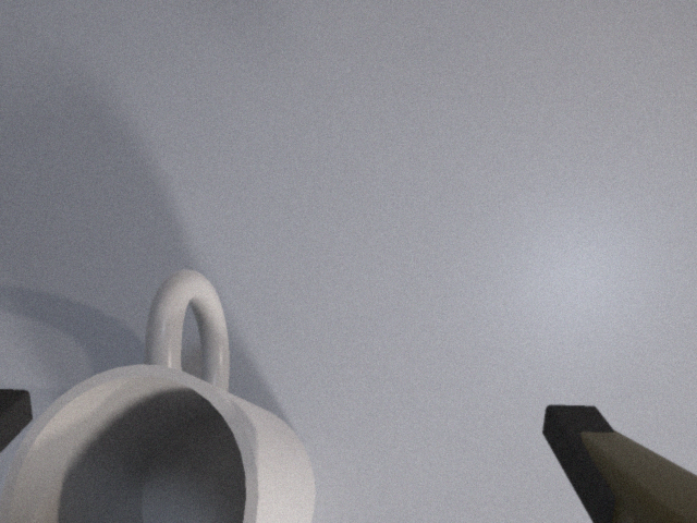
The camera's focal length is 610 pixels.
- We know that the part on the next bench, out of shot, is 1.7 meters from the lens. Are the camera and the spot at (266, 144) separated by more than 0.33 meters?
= Nope.
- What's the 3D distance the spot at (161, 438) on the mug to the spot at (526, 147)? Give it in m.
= 0.183
